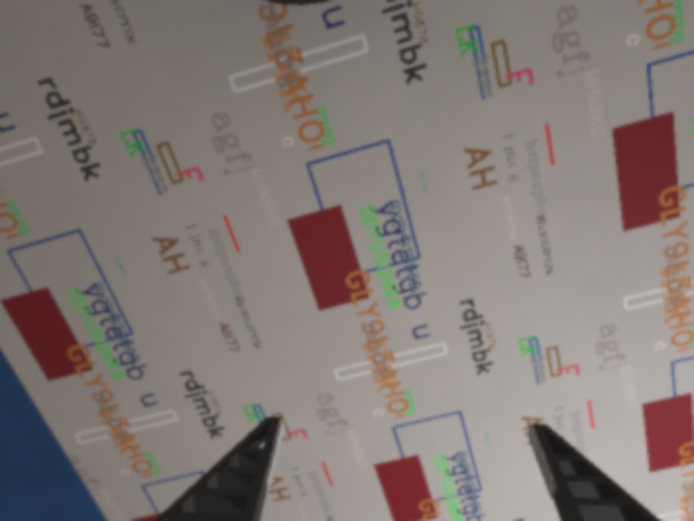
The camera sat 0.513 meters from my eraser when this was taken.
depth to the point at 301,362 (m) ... 0.382
